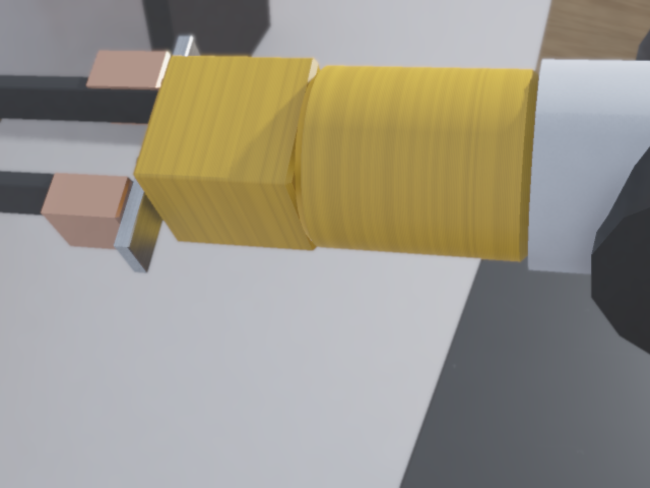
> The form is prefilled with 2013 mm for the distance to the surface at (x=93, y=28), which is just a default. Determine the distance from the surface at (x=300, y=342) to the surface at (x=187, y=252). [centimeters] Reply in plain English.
Somewhere around 30.2 centimetres.
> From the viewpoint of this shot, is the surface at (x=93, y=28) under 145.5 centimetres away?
nope
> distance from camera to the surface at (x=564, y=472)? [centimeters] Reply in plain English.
Approximately 60.7 centimetres.
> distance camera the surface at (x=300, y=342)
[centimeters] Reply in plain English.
About 171.5 centimetres.
